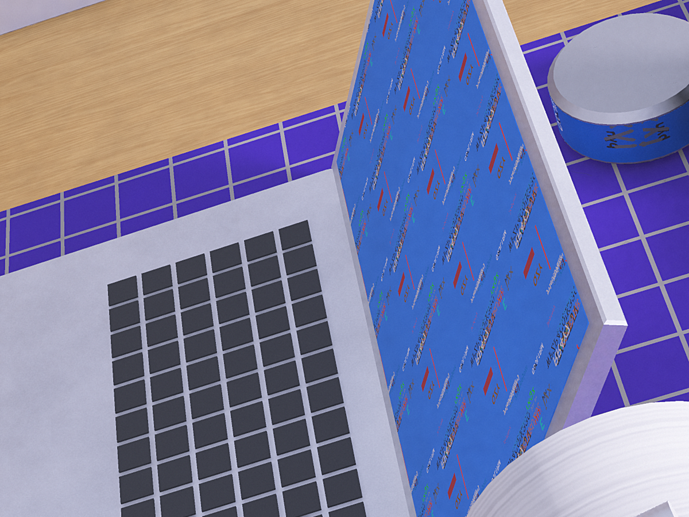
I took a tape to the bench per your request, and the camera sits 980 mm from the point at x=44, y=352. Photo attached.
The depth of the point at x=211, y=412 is 907 mm.
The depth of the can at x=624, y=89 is 954 mm.
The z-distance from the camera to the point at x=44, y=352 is 980 mm.
